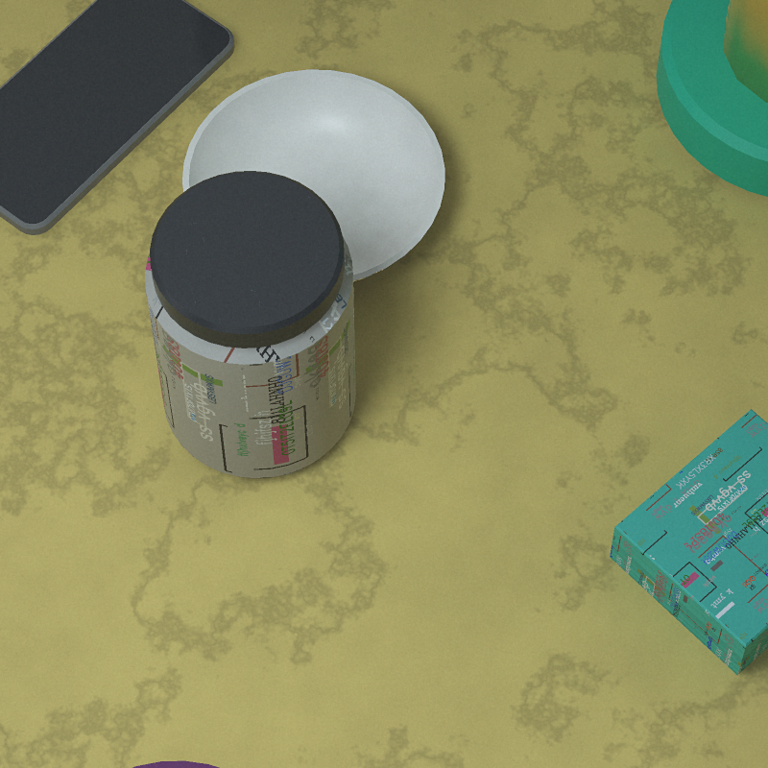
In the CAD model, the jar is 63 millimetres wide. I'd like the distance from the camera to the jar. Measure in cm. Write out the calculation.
True size ≈ 6.3 cm (your figure)
Opposite edges: (152, 327), (354, 321)
Apparent size = √((354 - 152)² + (327 - 321)²) = 202 px
Focal length ≈ 2560 px
Distance = focal length · true size / apparent size = 2560 · 6.3 / 202 = 79.8 cm
